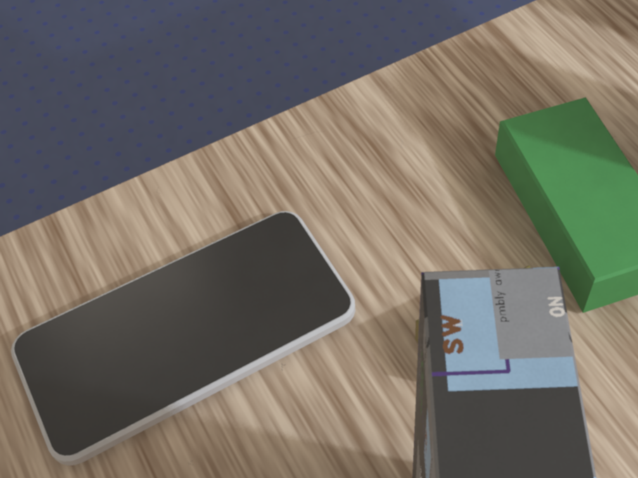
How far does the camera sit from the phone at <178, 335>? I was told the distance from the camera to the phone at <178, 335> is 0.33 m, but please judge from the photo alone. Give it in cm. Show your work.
Actual size ≈ 15.2 cm
Edge pixels: (31, 407), (328, 259)
Size in pixels = √((328 − 31)² + (407 − 259)²) = 332 px
Focal length ≈ 880 px
Depth = focal length × actual size ÷ size in pixels = 880 × 15.2 ÷ 332 = 40.3 cm
